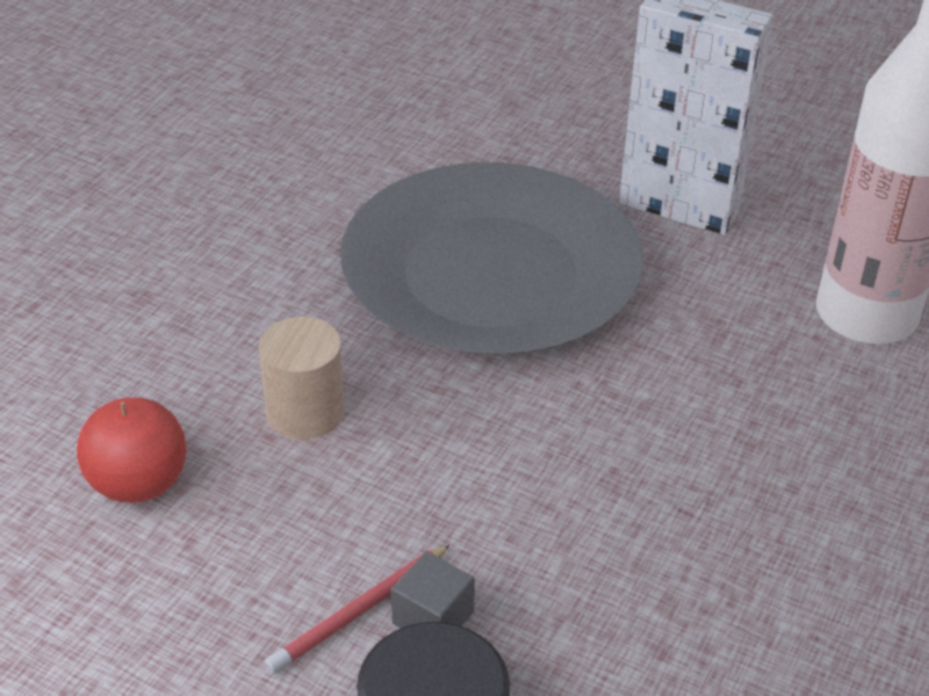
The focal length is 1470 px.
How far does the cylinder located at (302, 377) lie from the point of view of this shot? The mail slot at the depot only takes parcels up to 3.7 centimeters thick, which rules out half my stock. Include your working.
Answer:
Physical span ≈ 8.2 cm
Endpoints: (296, 317), (307, 438)
Span in the image = √((307 − 296)² + (438 − 317)²) = 121 px
Distance = focal length × physical span / span in the image = 1470 × 8.2 / 121 = 99.6 cm
